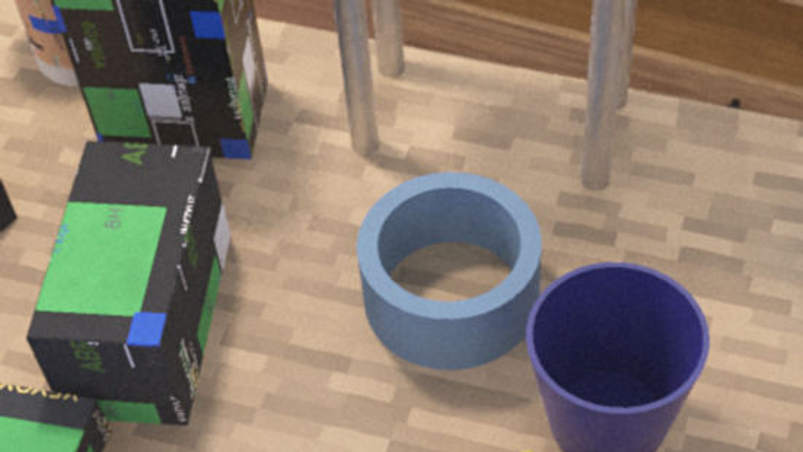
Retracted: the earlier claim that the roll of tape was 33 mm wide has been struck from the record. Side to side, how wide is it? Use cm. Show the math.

Distance from the camera ≈ 77.2 cm
Edge pixels: (360, 271), (539, 271)
Size in the image = 539 - 360 = 179 px
Focal length ≈ 1480 px
True size = distance from the camera · size in the image / focal length = 77.2 · 179 / 1480 = 9.3 cm
